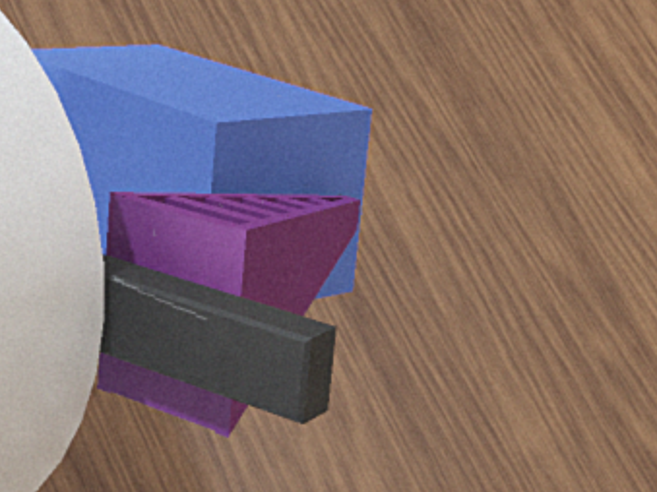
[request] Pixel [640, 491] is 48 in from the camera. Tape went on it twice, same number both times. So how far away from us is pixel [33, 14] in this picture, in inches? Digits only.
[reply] 53.9
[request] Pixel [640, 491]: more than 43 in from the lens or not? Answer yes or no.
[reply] yes
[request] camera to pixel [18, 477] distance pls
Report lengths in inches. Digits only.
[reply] 7.5
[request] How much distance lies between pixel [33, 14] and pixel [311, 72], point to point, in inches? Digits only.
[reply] 11
